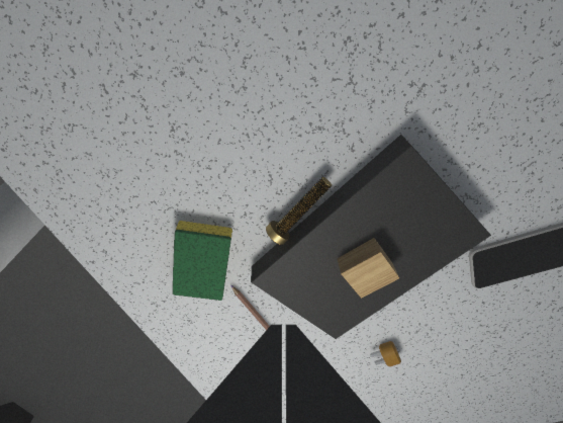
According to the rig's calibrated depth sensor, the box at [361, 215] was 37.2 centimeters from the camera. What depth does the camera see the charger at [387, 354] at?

about 50.2 centimeters

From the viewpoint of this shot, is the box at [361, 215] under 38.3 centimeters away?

yes

